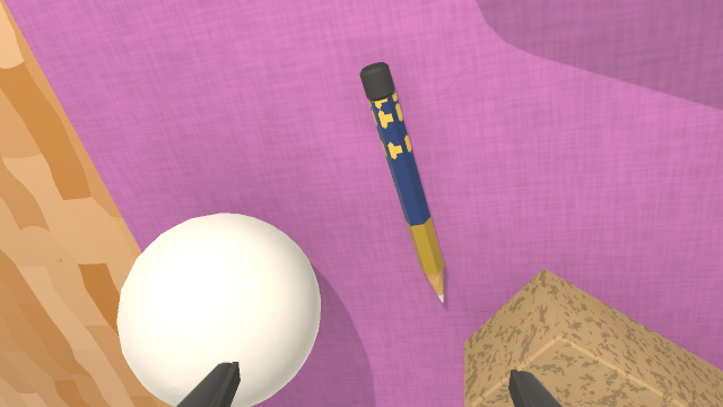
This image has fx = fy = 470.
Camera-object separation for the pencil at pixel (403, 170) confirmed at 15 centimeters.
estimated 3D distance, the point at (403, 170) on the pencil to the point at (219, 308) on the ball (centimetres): 6.8
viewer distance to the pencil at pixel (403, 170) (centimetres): 15
